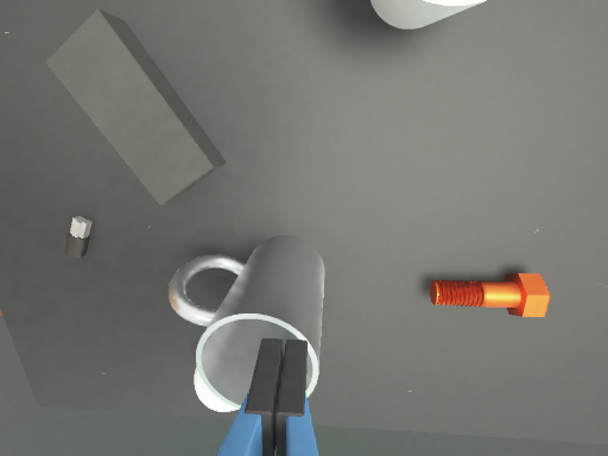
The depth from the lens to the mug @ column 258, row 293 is 6.9 in.
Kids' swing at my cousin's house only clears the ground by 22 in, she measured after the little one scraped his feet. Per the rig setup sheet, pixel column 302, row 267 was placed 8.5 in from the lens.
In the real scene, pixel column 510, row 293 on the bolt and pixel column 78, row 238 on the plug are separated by 13.6 in, point to point.
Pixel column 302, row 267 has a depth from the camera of 8.5 in.
